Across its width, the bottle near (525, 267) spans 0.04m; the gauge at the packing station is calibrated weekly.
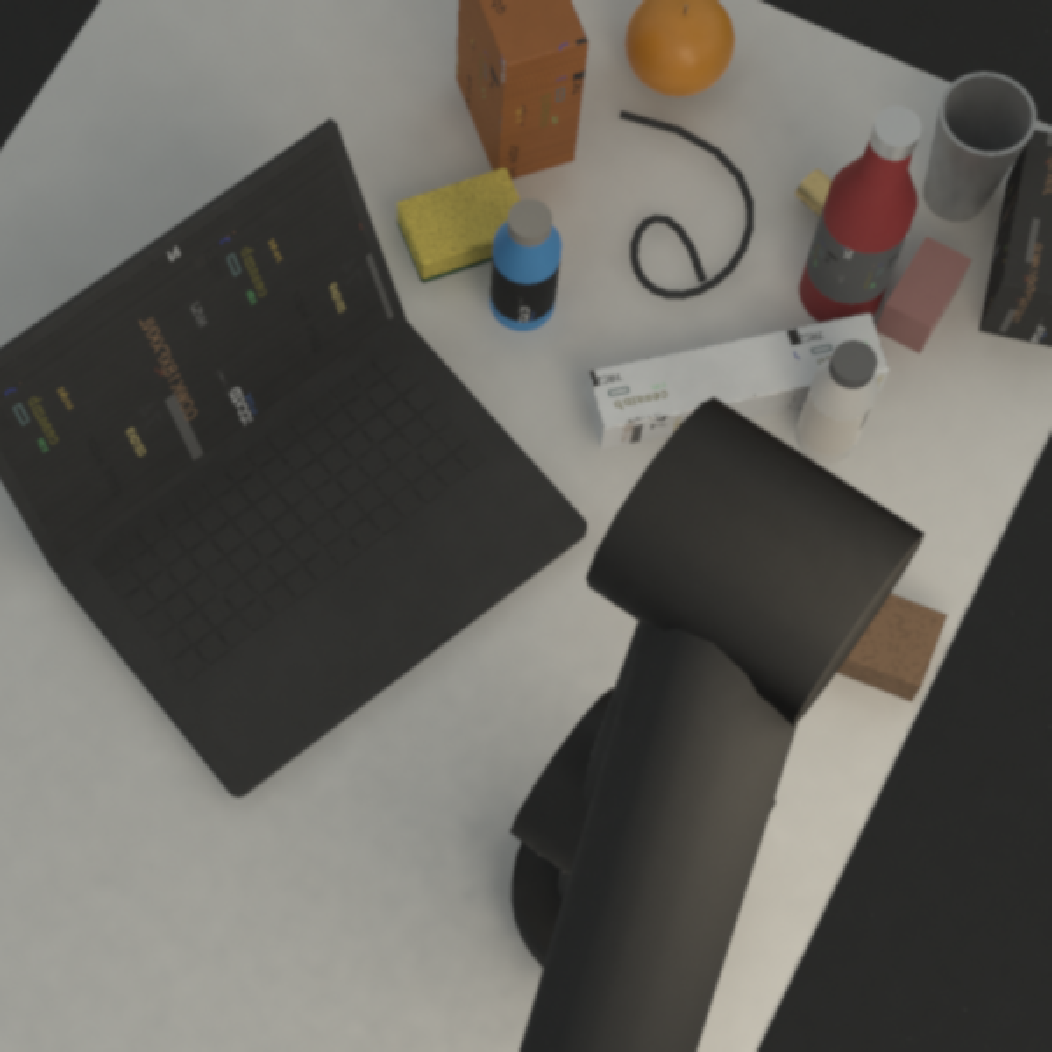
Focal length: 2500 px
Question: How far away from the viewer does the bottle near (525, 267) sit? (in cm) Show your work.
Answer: True size = 4.0 cm, as given
Edges: (493, 262), (558, 267)
Size in pixels = sqrt((558 - 493)^2 + (267 - 262)^2) = 65 px
Distance from the camera = focal length * true size / size in pixels = 2500 * 4.0 / 65 = 153.8 cm
